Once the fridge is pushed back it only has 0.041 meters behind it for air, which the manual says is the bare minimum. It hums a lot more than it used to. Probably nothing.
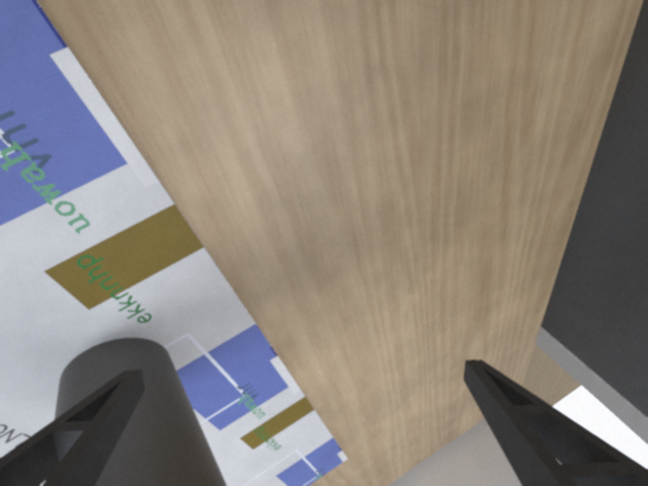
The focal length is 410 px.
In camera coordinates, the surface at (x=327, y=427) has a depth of 0.398 meters.
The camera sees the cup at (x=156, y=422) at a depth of 0.179 meters.
